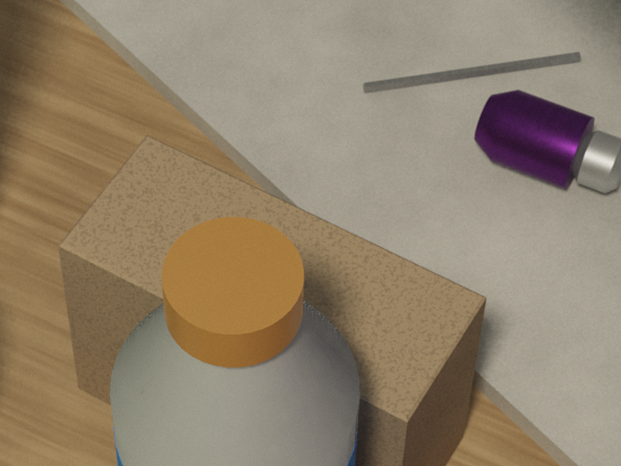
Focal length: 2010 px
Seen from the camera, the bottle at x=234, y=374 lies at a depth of 42.9 cm.
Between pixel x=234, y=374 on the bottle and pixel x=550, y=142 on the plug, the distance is 20 cm.
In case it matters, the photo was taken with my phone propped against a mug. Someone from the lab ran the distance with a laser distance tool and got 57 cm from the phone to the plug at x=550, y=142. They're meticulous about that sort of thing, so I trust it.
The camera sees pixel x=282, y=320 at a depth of 39.7 cm.
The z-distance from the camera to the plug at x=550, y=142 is 57 cm.
